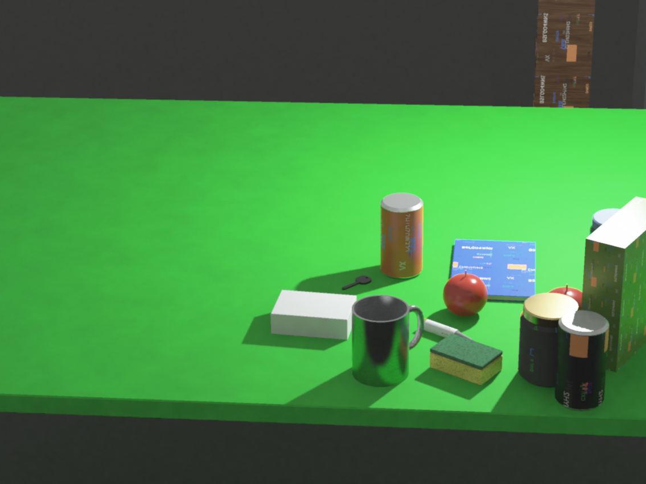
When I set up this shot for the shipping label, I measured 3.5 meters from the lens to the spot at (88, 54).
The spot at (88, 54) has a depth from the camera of 3.5 meters.
